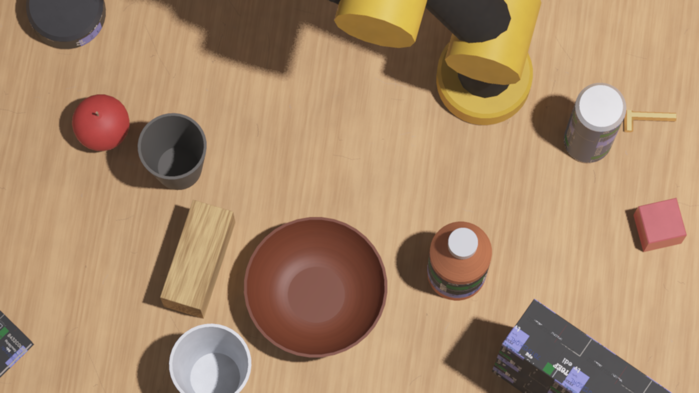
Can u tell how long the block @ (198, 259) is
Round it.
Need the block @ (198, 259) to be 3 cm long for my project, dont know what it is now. 12 cm
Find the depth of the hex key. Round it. 239 cm
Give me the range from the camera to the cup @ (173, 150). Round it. 238 cm
